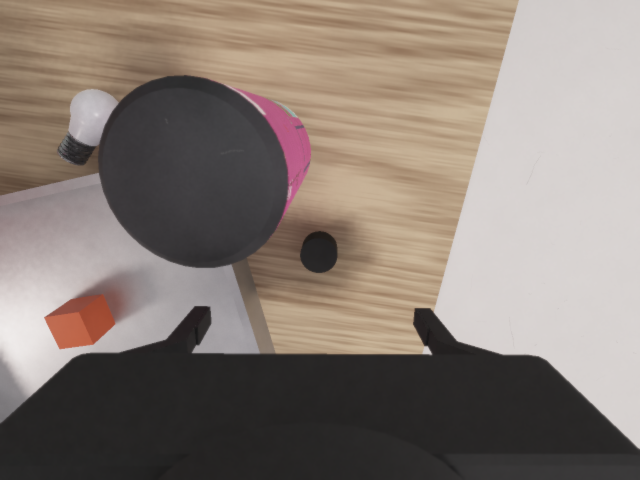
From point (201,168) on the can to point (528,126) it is 0.207 meters.
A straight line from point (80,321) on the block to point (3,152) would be 0.127 meters long.
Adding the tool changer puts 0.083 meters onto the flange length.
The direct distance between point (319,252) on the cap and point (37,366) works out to 0.263 meters.
